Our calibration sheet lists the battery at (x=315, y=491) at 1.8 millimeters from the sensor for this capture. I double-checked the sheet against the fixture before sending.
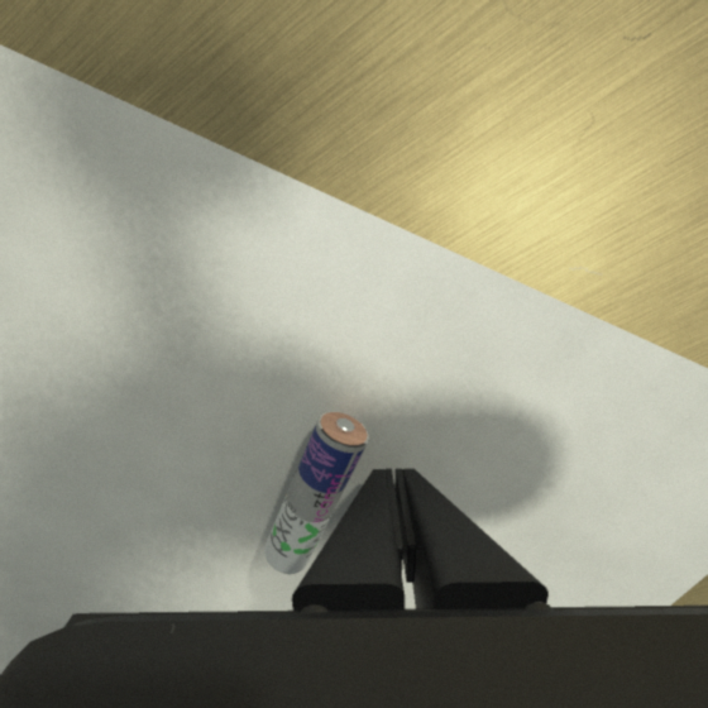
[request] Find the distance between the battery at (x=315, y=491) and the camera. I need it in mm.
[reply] It looks closer to 98 millimeters, so I'd double-check that 1.8 millimeters.
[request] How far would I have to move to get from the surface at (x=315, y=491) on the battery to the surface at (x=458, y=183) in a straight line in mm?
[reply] 81 millimeters.
